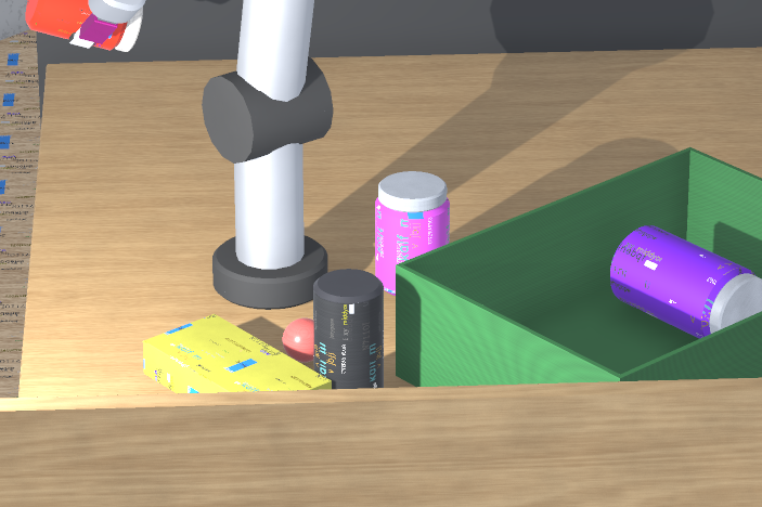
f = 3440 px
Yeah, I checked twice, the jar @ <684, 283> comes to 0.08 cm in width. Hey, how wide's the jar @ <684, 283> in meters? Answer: It looks closer to 0.08 metres, so I'd double-check that 0.08 cm.
